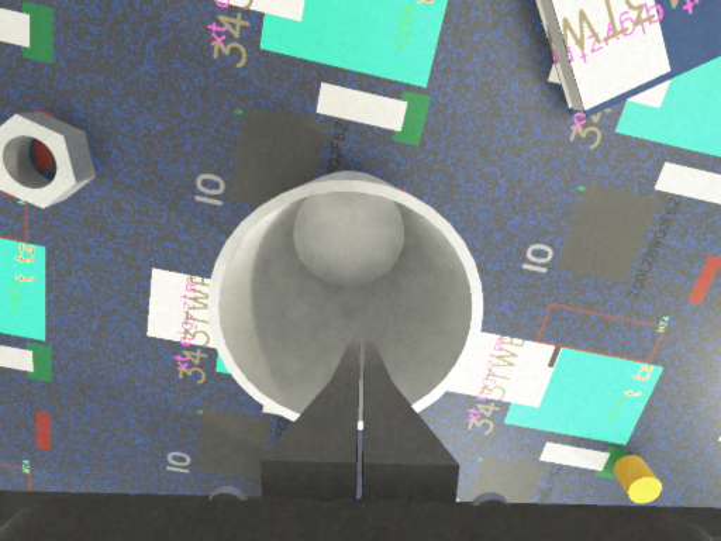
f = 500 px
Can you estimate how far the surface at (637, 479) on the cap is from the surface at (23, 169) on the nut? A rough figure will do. 32 centimetres.
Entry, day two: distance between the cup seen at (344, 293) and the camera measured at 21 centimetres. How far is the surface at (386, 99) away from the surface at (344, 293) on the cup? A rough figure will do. 8 centimetres.
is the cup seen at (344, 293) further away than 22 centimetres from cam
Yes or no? No.
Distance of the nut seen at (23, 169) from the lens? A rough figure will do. 19 centimetres.
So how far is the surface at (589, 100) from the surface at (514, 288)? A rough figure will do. 8 centimetres.
